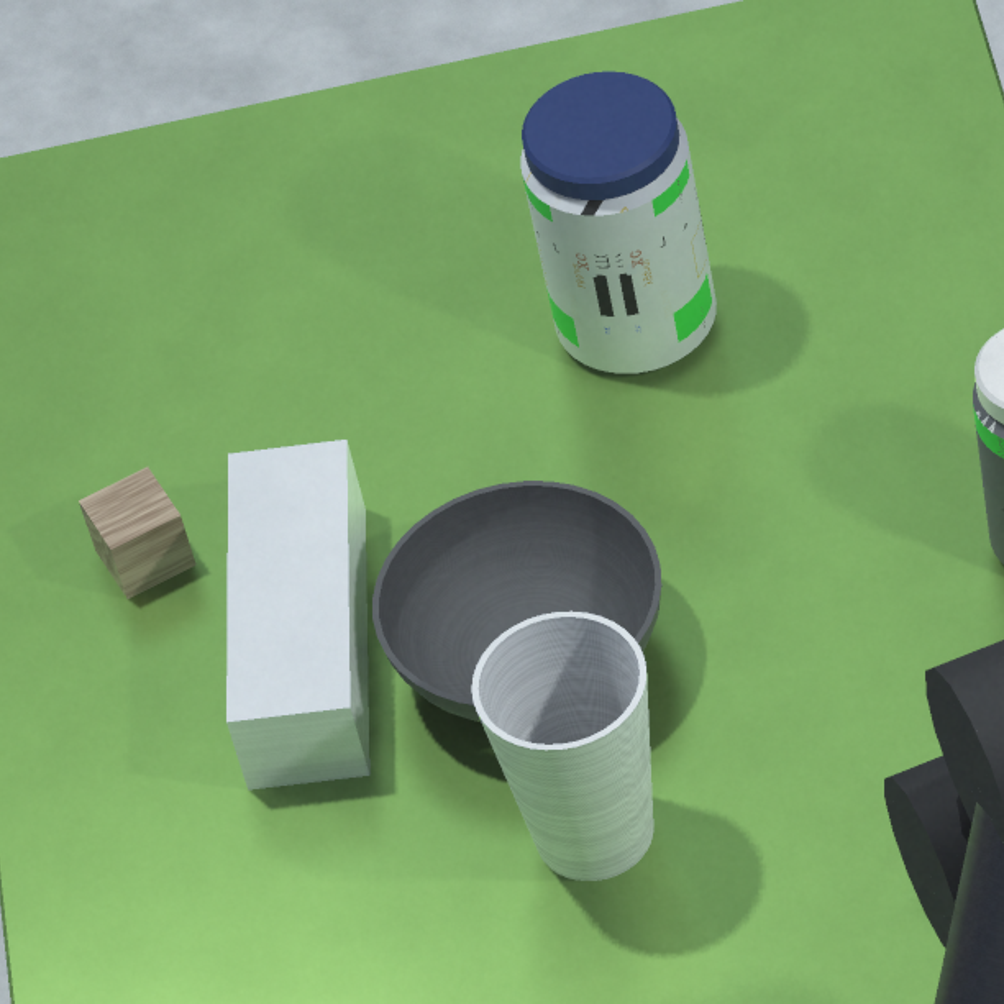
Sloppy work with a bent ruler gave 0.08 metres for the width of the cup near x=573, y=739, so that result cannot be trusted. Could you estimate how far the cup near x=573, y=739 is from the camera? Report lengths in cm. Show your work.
Real span: about 6.8 cm
Edge pixels: (495, 750), (649, 743)
Span in pixels = sqrt((649 - 495)^2 + (750 - 743)^2) = 154 px
Focal length: about 5110 px
Depth = focal length * real span / span in pixels = 5110 * 6.8 / 154 = 225.6 cm
